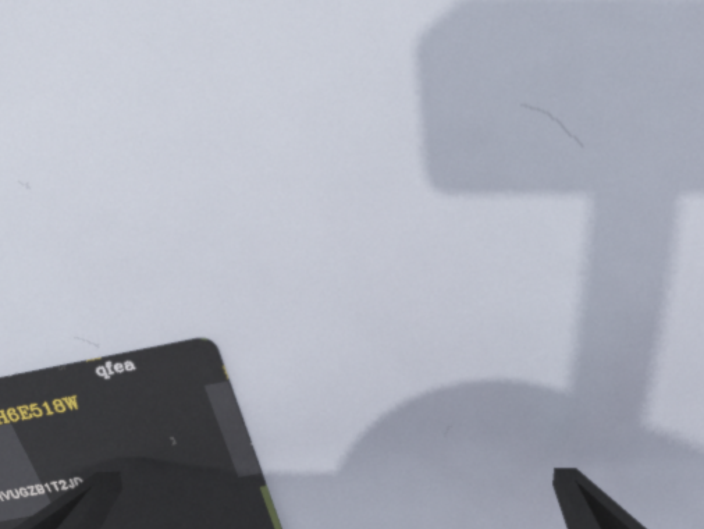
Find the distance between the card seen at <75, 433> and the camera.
Approximately 5 inches.
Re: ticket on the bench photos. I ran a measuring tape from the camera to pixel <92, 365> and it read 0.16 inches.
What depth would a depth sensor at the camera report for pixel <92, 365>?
I think there's been a mix-up: it looks like 4.7 inches, not 0.16 inches.
